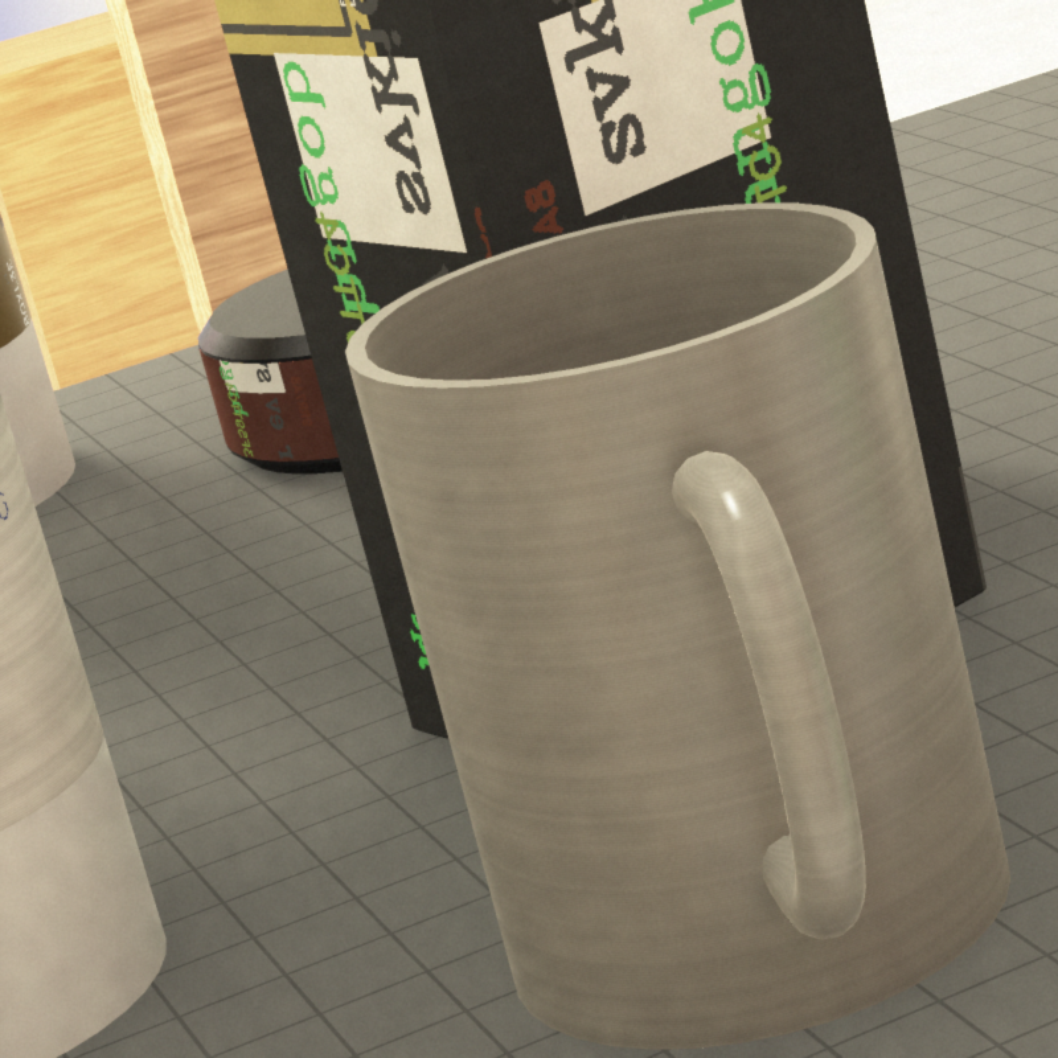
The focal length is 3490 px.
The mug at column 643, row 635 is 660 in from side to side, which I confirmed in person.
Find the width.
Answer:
It looks closer to 3.1 in, so I'd double-check that 660 in.
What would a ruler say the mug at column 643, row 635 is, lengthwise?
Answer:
Approx. 5.3 in
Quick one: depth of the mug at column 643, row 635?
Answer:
Approx. 19.7 in
